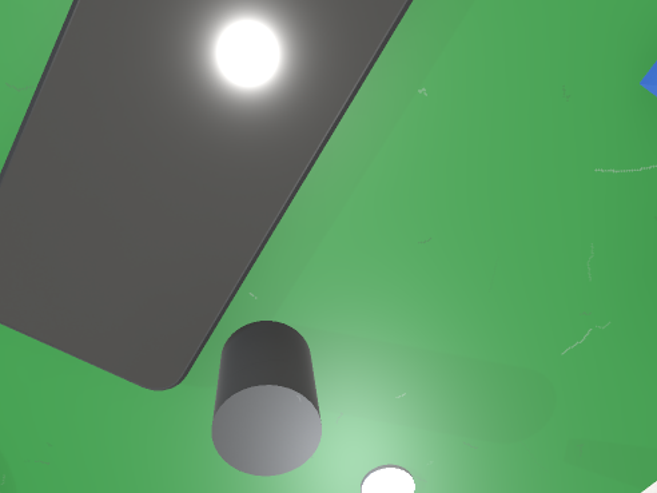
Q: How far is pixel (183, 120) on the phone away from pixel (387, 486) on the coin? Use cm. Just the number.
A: 14.9
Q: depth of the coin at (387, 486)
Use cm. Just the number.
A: 21.3
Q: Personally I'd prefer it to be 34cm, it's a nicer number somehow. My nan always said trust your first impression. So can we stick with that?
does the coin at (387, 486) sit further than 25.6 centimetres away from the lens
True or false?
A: false
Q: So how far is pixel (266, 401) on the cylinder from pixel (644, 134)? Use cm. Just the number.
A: 13.6
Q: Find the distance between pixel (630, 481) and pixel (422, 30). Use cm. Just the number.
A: 18.6
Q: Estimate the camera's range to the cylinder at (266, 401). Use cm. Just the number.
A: 15.3
